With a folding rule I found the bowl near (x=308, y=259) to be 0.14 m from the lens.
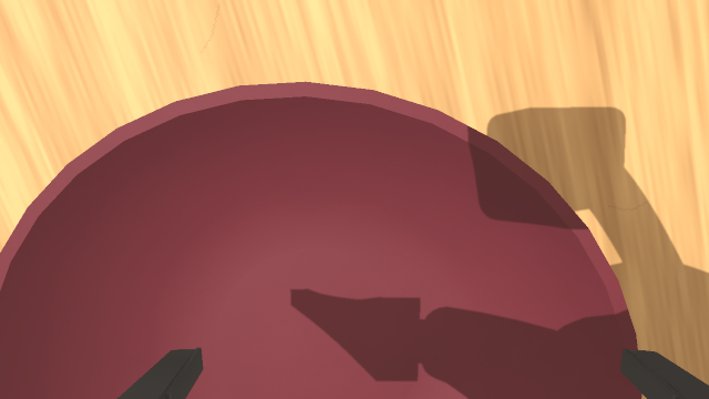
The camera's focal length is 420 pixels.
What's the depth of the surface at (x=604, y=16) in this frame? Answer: 0.127 m
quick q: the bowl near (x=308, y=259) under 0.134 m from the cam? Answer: no
